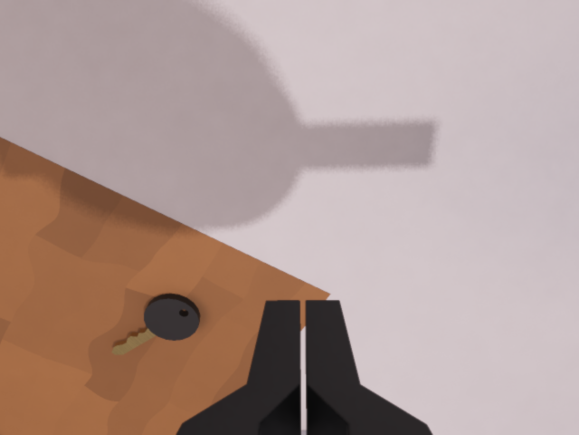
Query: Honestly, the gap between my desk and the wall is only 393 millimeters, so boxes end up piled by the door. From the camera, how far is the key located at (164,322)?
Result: 192 millimeters
